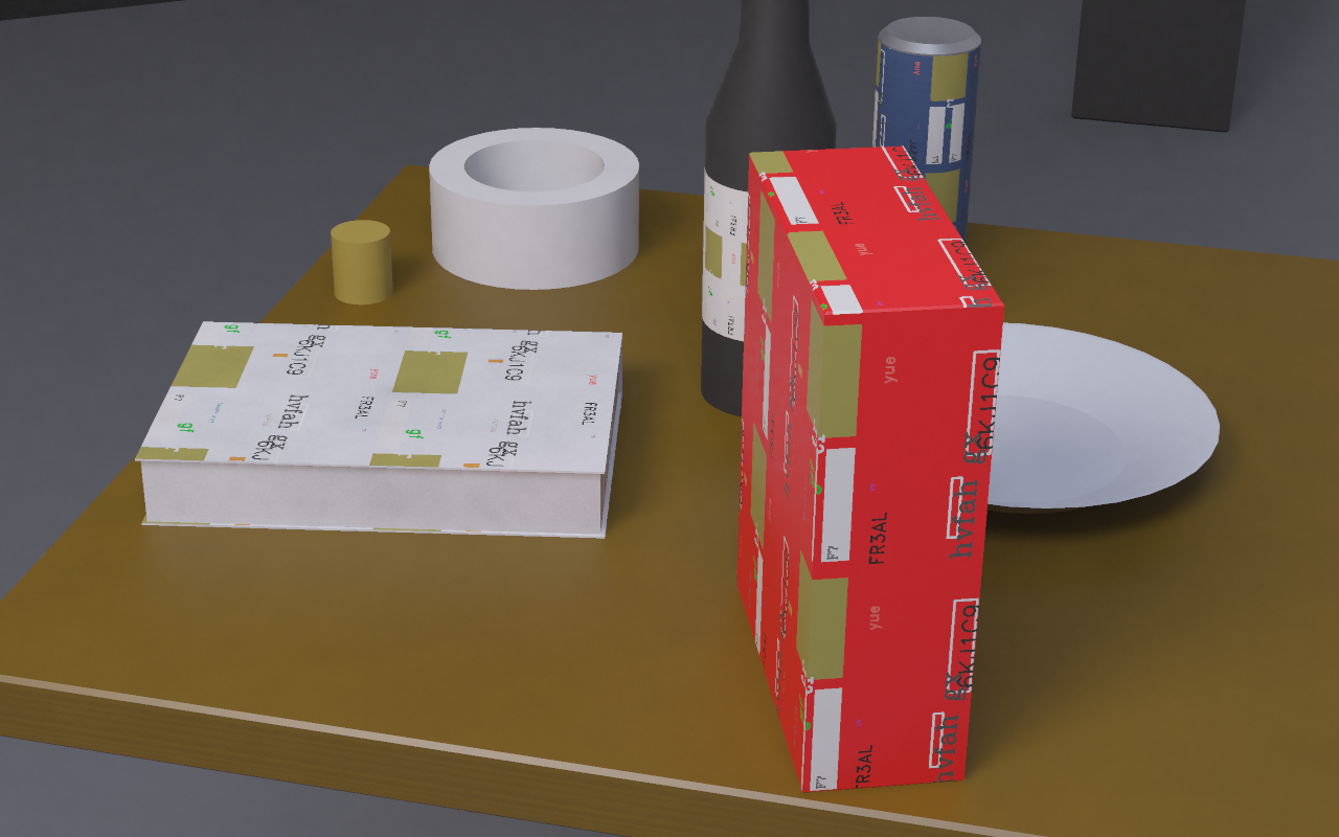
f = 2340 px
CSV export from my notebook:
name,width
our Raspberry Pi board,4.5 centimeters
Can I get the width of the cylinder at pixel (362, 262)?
Maybe 3 centimeters.
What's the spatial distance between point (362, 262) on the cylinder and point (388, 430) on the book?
My estimate is 20.4 centimeters.
